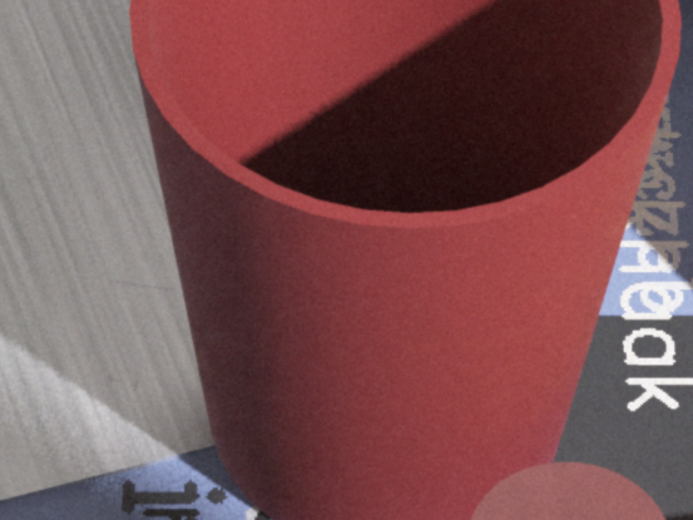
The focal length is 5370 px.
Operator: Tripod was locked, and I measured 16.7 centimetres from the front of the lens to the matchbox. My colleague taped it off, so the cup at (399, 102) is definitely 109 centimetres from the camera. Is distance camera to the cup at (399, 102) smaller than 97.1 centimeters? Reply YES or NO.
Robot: NO
